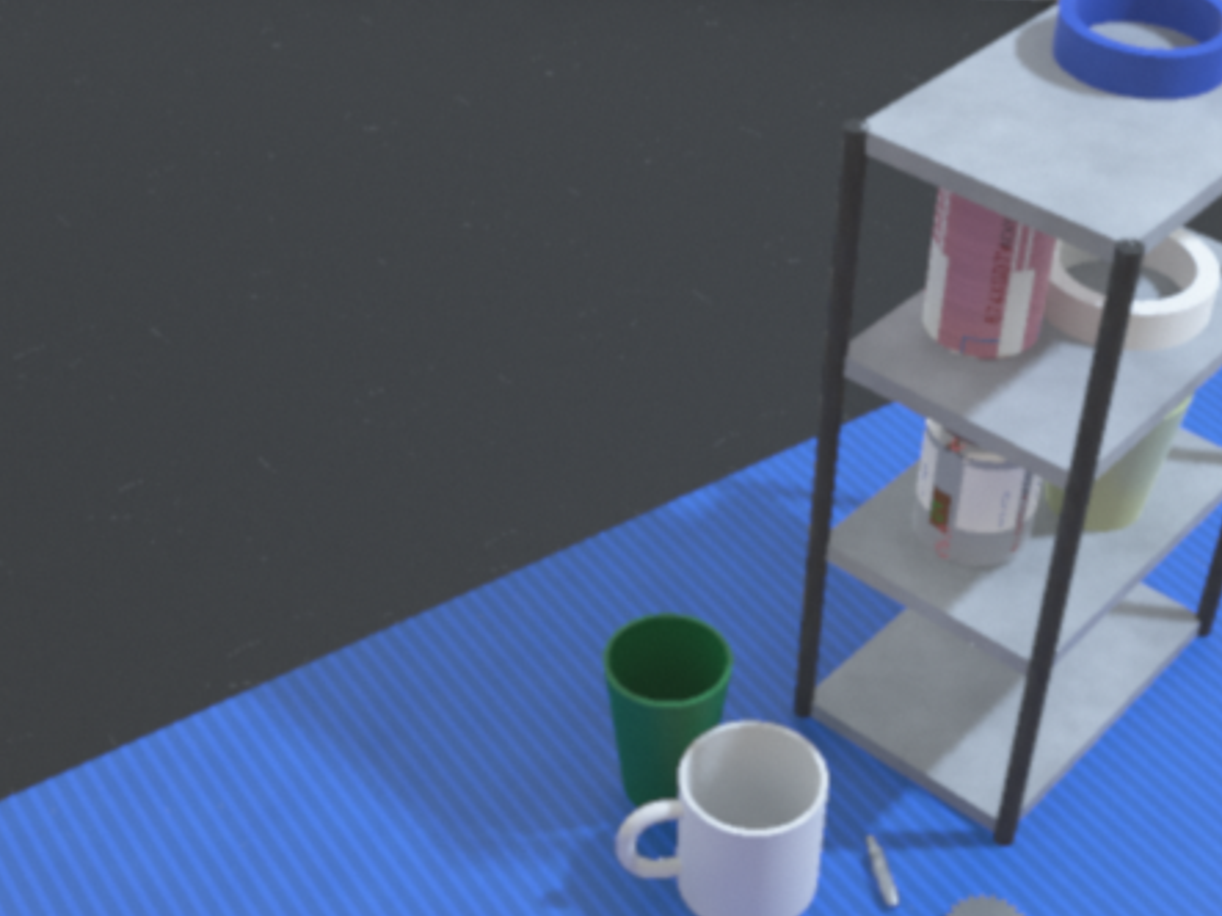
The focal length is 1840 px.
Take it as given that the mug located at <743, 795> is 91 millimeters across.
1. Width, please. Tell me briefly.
91 millimeters wide.
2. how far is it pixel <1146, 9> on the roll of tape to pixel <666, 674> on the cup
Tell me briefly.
Straight line: 461 millimeters.
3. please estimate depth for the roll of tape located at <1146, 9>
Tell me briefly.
It's 972 millimeters away.
